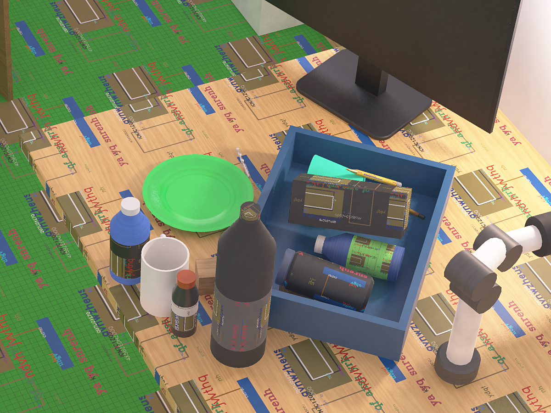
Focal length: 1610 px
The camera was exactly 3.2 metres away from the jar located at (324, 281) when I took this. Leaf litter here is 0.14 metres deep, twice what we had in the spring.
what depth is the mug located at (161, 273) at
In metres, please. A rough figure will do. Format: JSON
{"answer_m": 3.2}

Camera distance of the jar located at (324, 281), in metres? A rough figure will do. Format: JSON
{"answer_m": 3.2}

